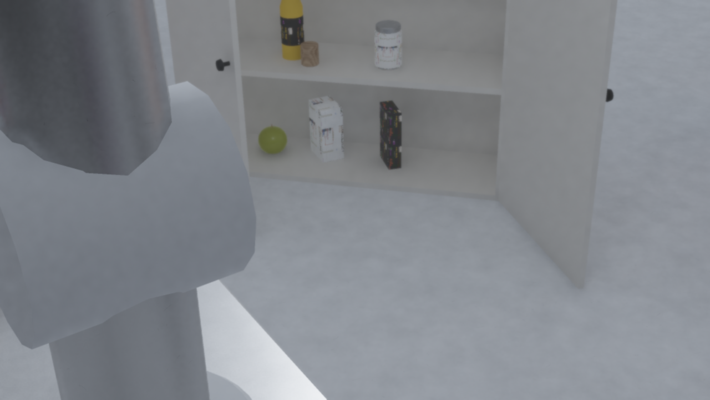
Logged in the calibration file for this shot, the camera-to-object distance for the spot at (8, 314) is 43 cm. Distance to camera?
The camera is 43 cm from the spot at (8, 314).
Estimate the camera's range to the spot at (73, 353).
That's 43 cm.
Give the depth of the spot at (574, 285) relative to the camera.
Depth: 217 cm.
